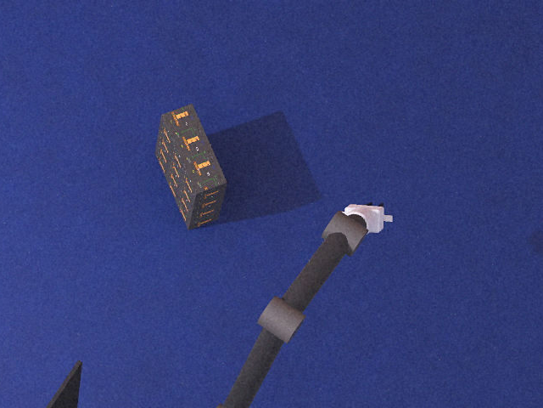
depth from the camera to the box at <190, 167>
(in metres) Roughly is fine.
4.6
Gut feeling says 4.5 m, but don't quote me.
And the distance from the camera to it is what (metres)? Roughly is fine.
4.6
